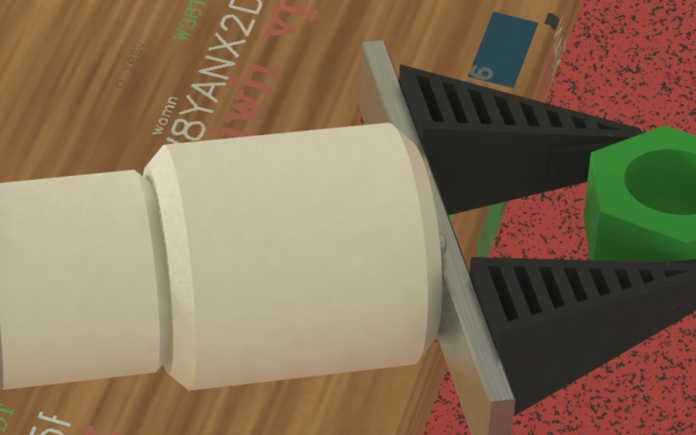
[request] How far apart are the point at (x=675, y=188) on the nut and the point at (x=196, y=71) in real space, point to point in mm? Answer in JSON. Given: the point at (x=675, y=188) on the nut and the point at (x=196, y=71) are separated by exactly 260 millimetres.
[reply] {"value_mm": 260}
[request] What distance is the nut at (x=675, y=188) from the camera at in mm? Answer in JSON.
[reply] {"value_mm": 824}
